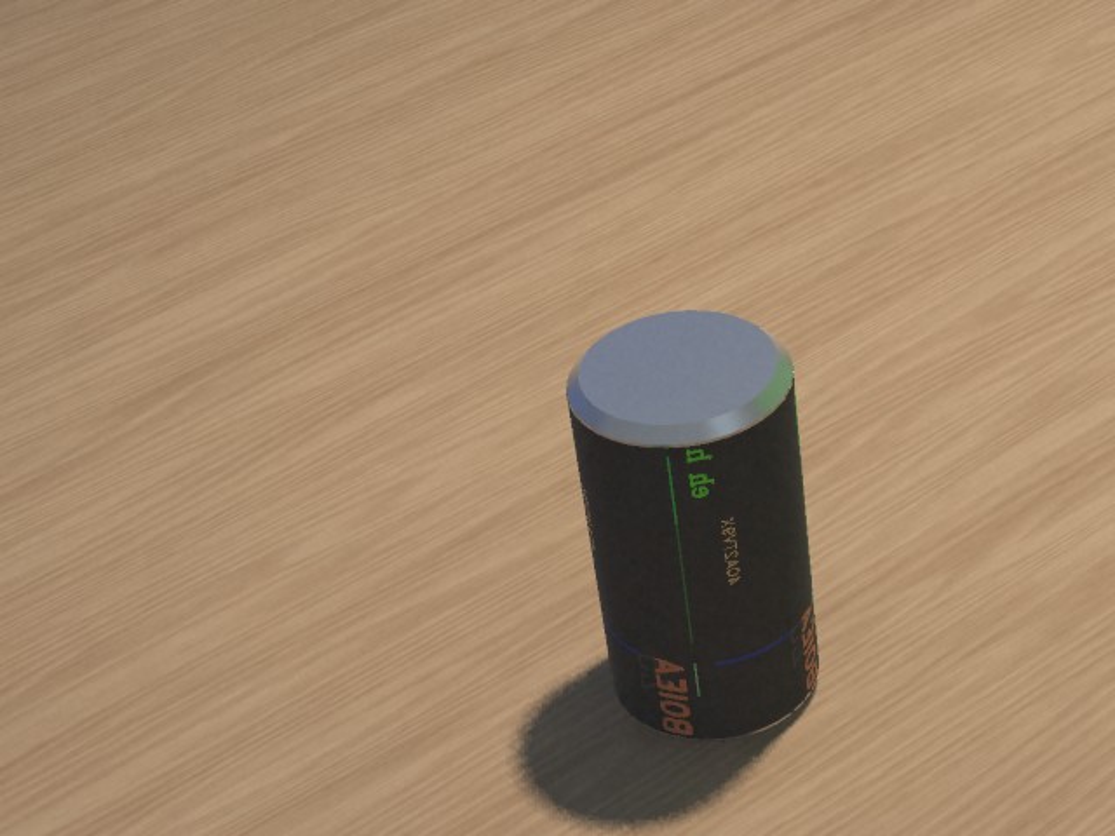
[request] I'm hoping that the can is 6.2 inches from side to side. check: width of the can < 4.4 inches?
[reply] Yes
